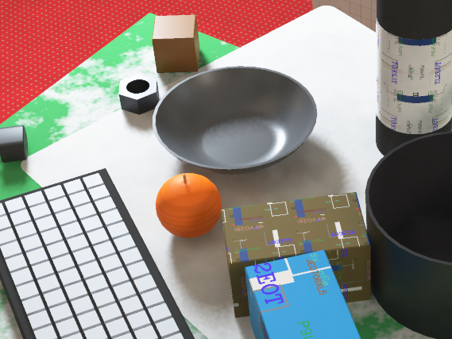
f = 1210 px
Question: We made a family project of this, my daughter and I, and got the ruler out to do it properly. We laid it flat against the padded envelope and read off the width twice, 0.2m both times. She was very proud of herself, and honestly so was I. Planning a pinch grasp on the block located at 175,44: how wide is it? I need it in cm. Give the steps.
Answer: Distance from the camera ≈ 128.4 cm
Edge pixels: (153, 44), (199, 43)
Size in the image = sqrt((199 - 153)^2 + (44 - 43)^2) = 46 px
Physical size = distance from the camera * size in the image / focal length = 128.4 * 46 / 1210 = 4.9 cm
